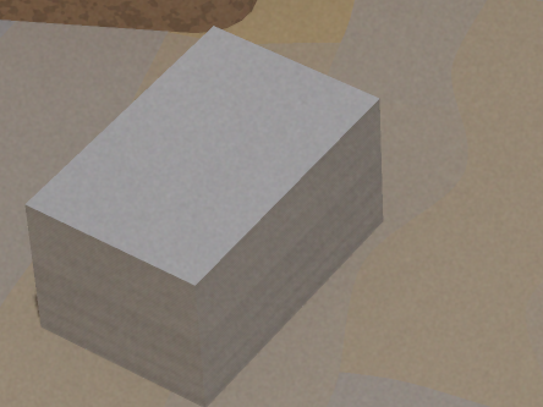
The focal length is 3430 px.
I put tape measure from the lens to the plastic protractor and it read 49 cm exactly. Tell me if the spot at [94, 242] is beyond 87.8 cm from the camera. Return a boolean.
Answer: false
